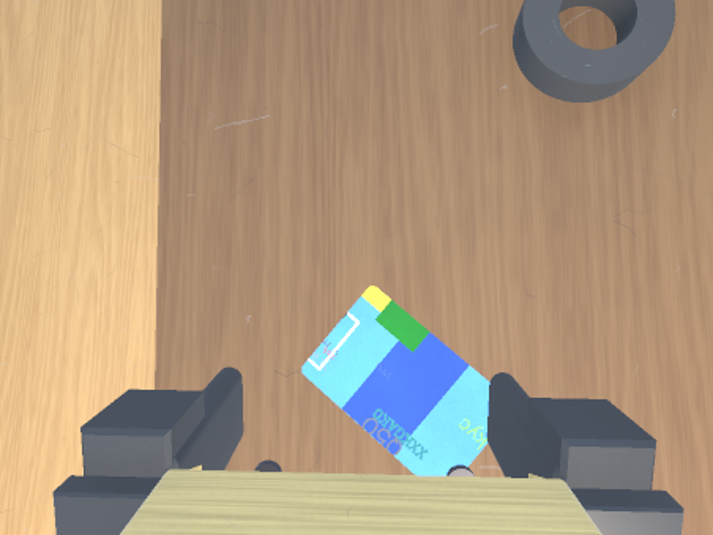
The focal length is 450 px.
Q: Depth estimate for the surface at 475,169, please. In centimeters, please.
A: Approximately 21.4 cm
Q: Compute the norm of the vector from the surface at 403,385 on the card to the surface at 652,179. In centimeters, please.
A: Approximately 14.7 cm
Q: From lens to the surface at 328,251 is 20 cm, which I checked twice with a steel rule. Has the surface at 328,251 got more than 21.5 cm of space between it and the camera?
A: No
